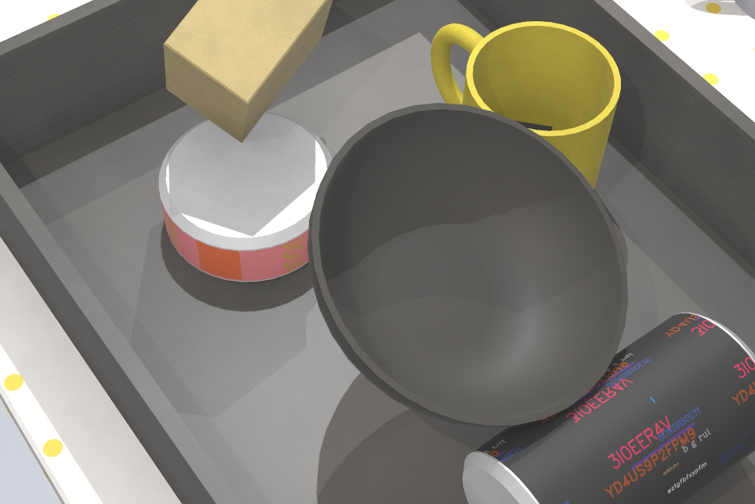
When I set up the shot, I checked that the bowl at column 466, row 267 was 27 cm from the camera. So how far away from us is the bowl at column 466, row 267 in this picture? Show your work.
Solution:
Depth = 27.0 cm, as given
Answer: 27.0 cm
